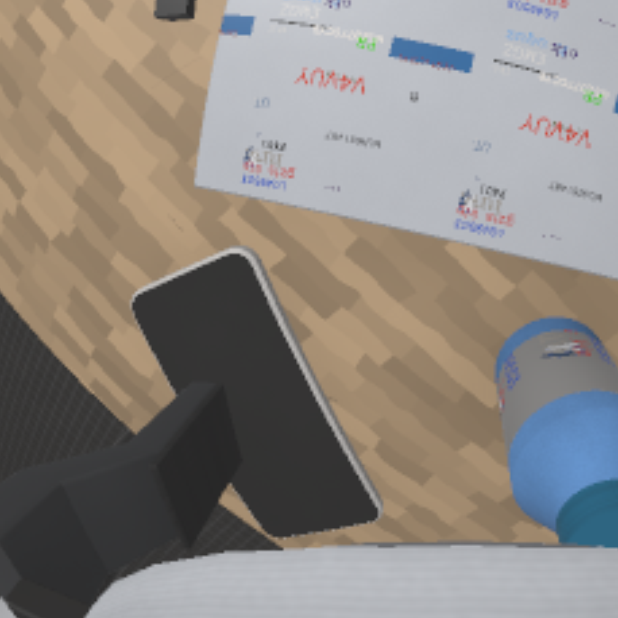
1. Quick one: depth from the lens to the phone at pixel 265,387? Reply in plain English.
The depth is 0.24 m.
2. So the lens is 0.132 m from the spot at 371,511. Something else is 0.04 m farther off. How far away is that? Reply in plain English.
Going by the figure you gave, it's 0.172 m.
